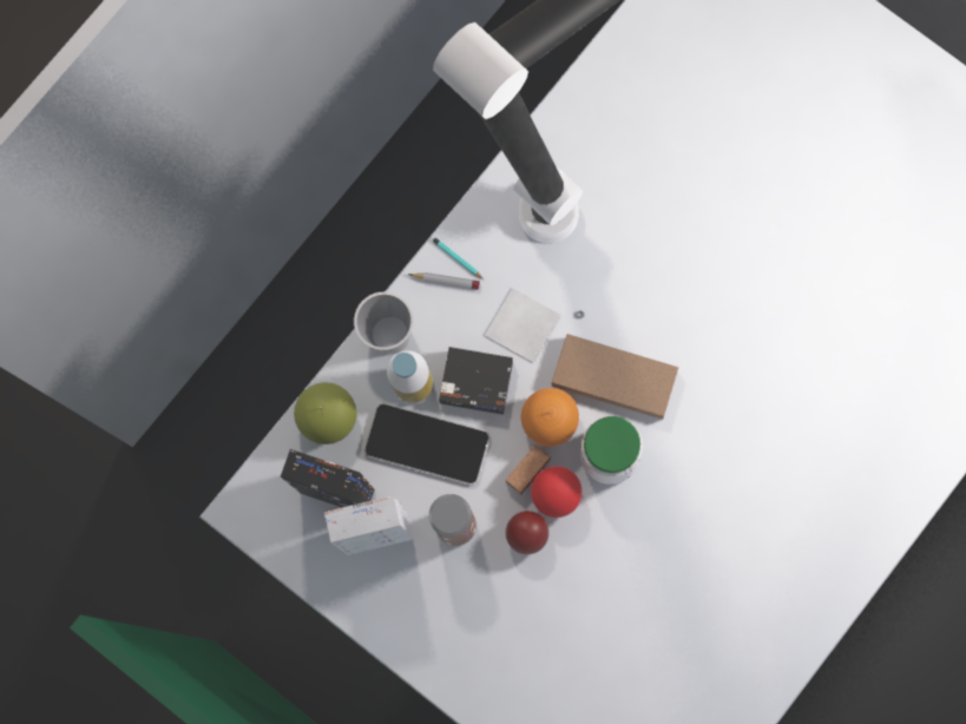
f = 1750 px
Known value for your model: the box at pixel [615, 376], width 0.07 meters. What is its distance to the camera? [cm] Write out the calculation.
Physical size = 7.0 cm (given)
Endpoints: (606, 402), (622, 350)
Size in the image = sqrt((622 - 606)**2 + (402 - 350)**2) = 54 px
Distance = focal length * physical size / size in the image = 1750 * 7.0 / 54 = 226.9 cm
